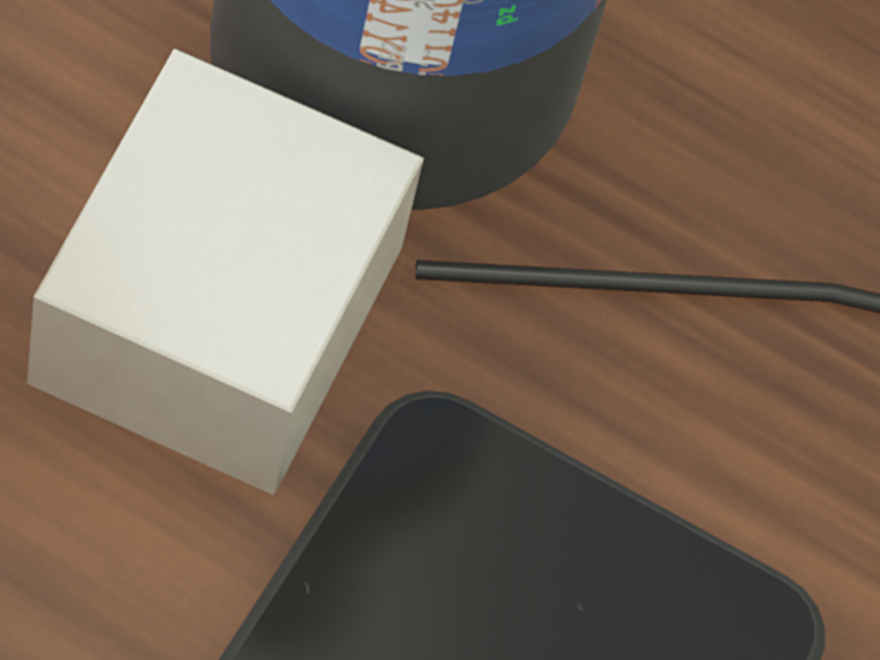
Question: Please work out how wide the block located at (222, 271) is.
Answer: It measures about 4.6 centimeters.

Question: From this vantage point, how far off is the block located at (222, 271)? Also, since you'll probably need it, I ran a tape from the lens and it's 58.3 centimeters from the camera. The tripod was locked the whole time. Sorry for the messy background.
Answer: It's 58.3 centimeters away.

